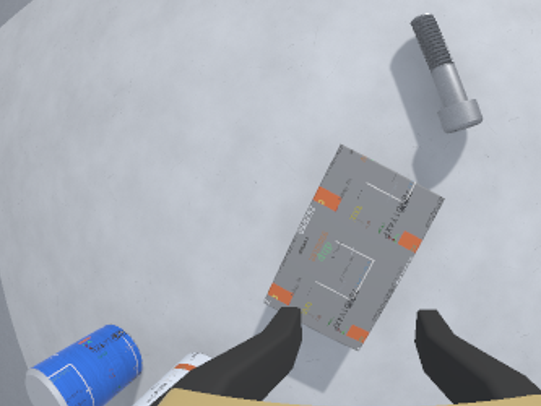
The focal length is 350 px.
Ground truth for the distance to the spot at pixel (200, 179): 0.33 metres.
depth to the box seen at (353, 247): 0.247 metres
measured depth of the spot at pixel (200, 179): 0.33 metres
